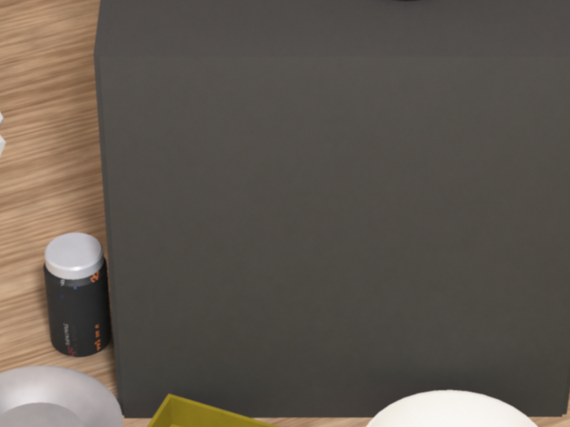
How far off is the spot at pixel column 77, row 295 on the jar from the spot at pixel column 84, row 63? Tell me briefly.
Approximately 0.52 m.
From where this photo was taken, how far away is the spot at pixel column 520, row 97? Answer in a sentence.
Its depth is about 1.54 m.
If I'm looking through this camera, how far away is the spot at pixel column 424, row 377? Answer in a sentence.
Its depth is about 1.73 m.
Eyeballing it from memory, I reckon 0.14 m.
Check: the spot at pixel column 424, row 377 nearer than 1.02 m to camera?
No
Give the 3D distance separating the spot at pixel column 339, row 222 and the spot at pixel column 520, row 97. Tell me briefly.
~0.2 m
